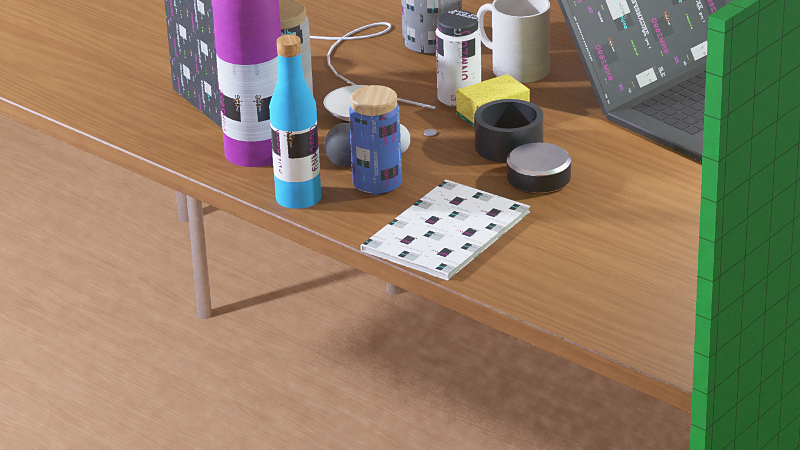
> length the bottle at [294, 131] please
around 0.24 m
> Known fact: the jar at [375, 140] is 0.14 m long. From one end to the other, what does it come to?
0.14 m
